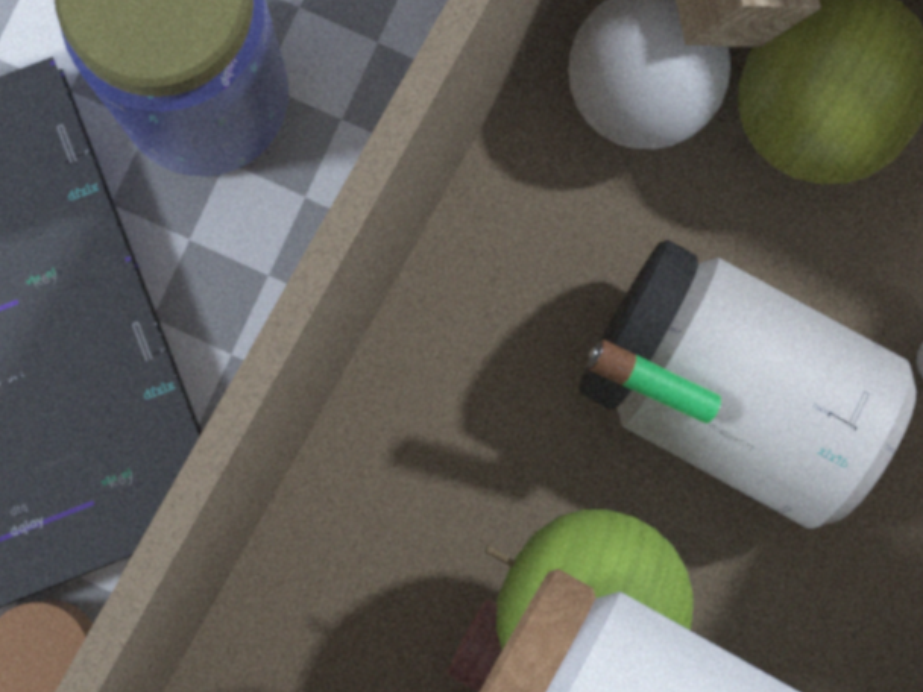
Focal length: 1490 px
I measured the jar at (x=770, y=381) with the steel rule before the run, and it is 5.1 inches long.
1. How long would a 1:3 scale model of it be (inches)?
1.7
